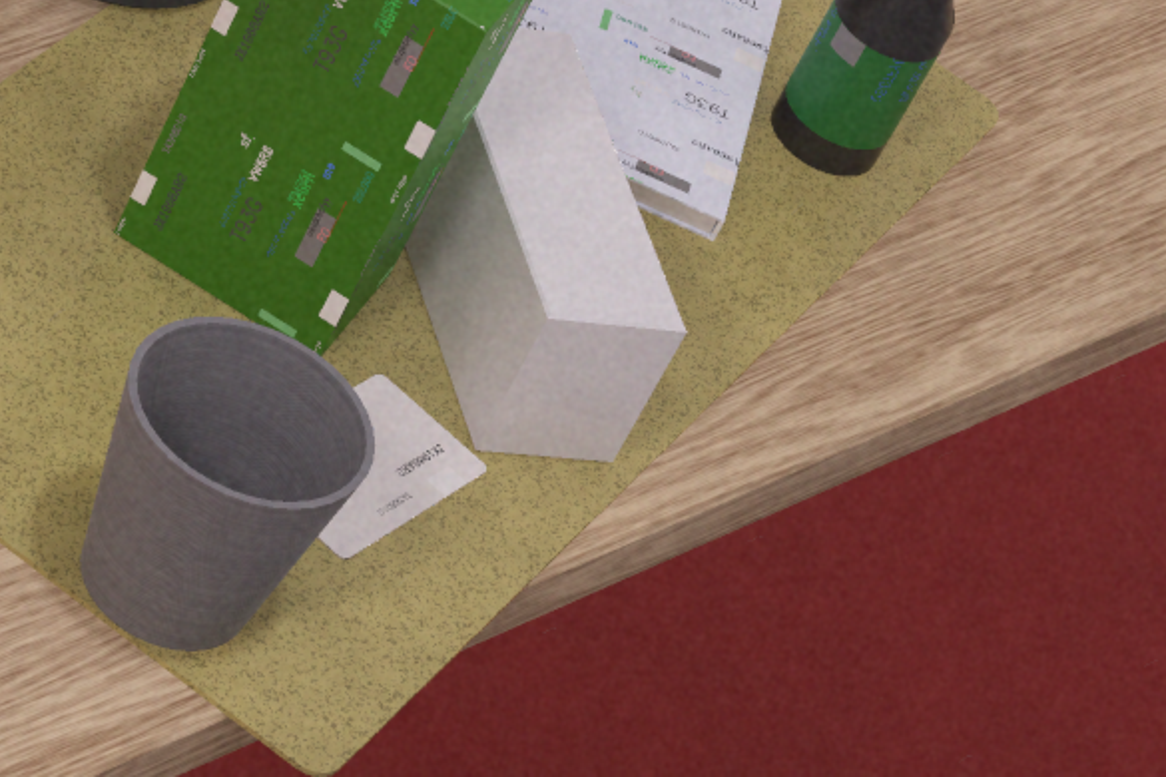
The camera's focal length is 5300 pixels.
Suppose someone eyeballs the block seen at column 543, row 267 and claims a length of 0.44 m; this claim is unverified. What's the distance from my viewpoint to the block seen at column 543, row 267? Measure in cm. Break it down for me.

Real size ≈ 13.7 cm
Edge pixels: (480, 101), (604, 460)
Apparent size = √((604 − 480)² + (460 − 101)²) = 380 px
Depth = focal length × real size / apparent size = 5300 × 13.7 / 380 = 191.1 cm
